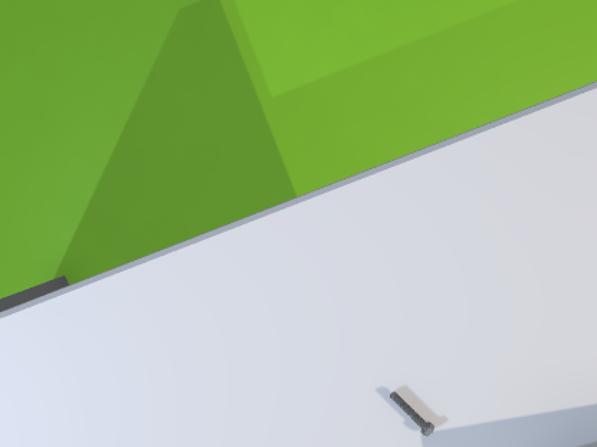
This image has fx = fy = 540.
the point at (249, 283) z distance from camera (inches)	7.7
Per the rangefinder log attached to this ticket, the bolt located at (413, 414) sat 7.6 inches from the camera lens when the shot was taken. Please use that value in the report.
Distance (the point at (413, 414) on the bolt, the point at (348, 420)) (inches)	1
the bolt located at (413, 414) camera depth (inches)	7.6
